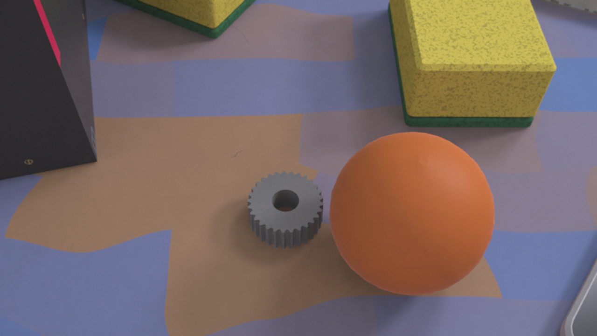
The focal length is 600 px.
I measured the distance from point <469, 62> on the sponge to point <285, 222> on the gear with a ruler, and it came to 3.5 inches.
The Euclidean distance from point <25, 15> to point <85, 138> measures 2.2 inches.
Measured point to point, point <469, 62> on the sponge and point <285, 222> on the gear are 3.5 inches apart.
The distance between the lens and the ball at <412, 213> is 6.3 inches.
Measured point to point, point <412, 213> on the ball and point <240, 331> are 2.6 inches apart.
